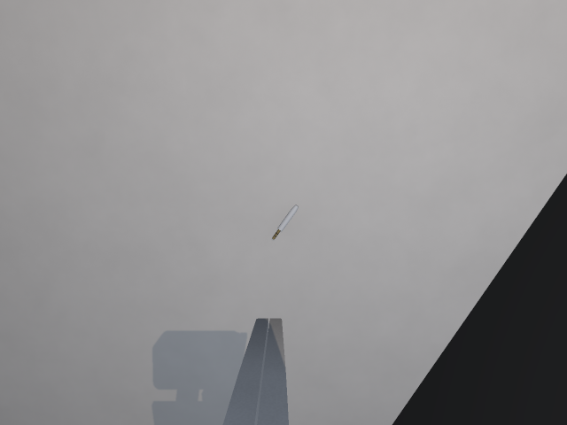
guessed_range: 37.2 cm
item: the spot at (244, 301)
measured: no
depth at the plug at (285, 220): 38 cm.
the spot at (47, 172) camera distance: 37 cm.
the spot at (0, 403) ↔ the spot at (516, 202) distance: 68.5 cm.
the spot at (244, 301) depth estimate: 41.1 cm.
